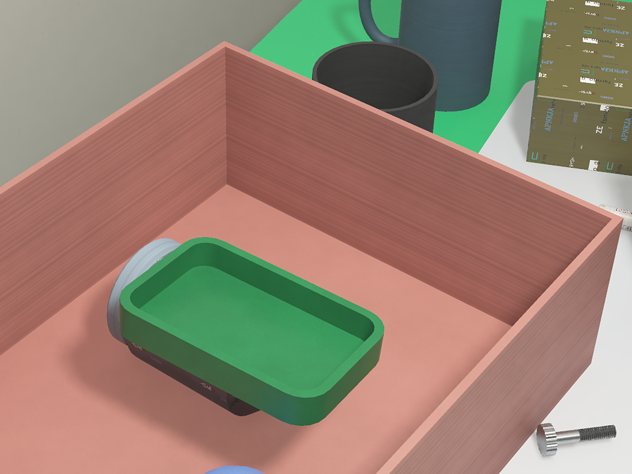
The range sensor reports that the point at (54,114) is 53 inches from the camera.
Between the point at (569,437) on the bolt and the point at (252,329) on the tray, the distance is 8 inches.
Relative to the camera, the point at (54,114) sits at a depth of 53 inches.
